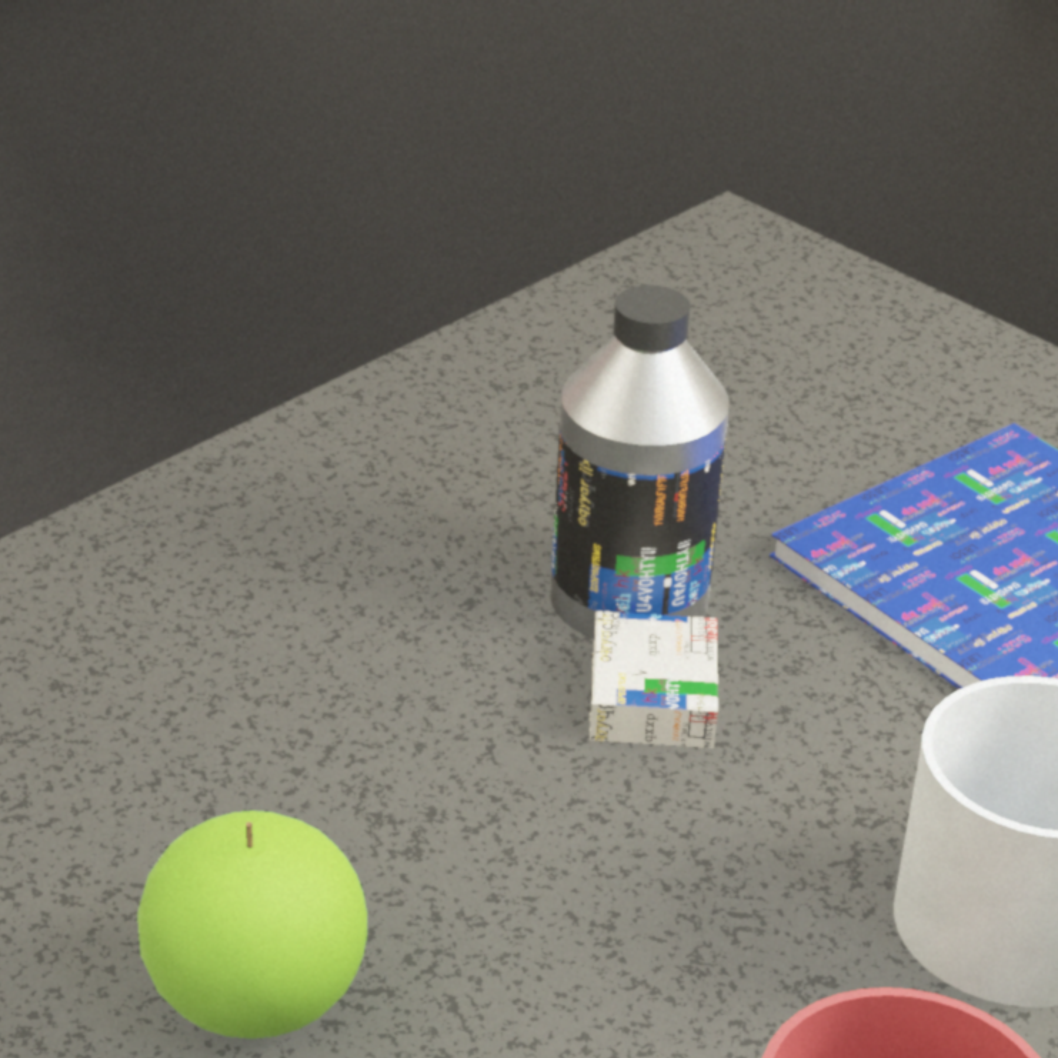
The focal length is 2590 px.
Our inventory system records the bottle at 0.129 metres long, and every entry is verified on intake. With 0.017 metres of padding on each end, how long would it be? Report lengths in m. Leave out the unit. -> 0.163
